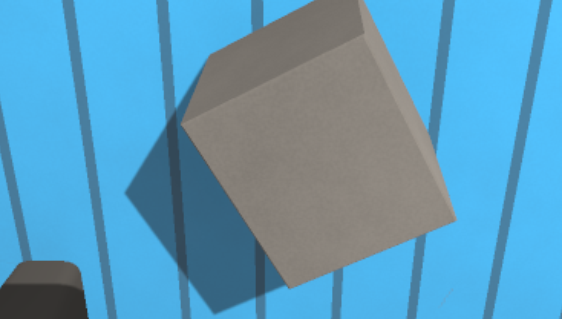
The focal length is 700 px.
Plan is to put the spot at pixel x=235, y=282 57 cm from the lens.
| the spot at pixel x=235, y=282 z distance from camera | 24 cm. |
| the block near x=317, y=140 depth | 16 cm. |
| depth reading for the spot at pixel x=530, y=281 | 23 cm. |
